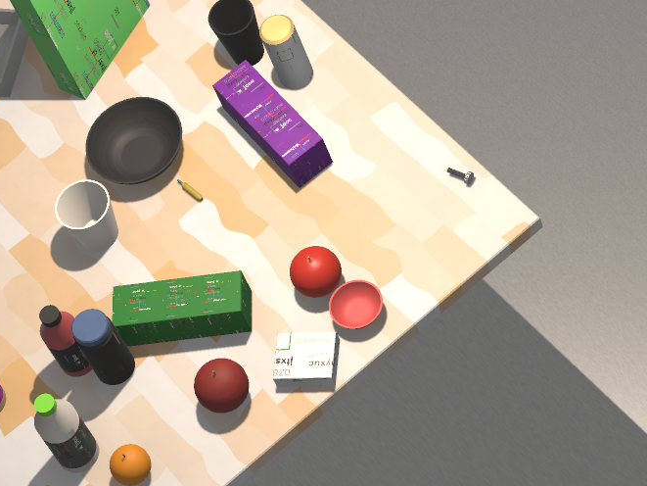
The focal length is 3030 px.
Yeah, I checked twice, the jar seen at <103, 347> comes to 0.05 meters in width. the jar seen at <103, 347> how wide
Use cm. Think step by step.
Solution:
Physical size ≈ 5.0 cm, as given
There's nothing to calculate: the width is 5.0 cm.
